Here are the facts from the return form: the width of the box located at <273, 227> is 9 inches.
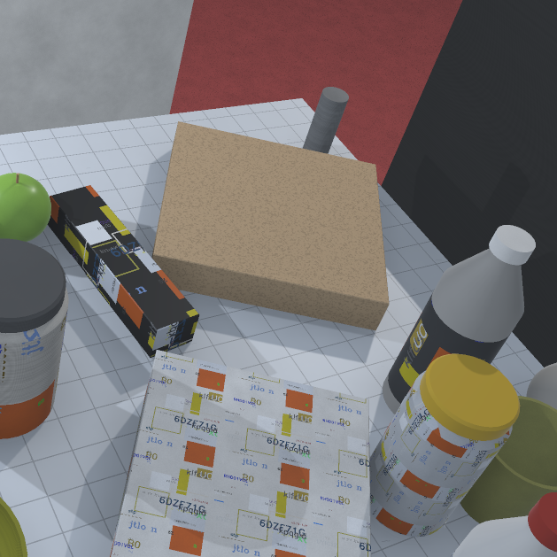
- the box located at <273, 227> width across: 9 inches
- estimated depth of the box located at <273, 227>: 35 inches
